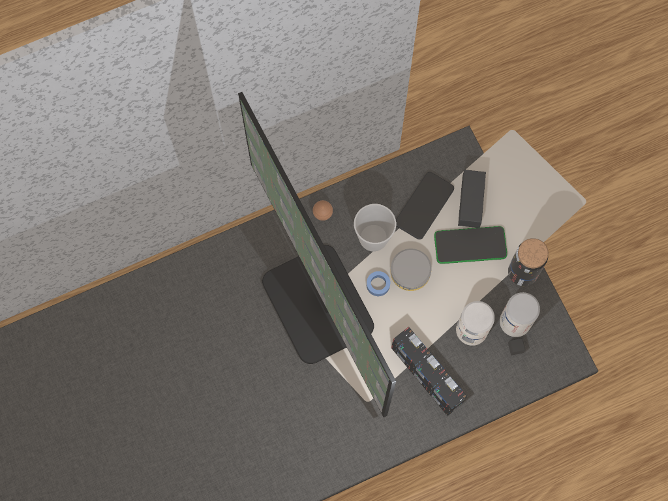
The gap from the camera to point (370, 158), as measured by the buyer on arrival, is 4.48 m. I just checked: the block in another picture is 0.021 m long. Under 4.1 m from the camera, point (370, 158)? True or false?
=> false
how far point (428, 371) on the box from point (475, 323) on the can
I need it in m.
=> I get 0.17 m.
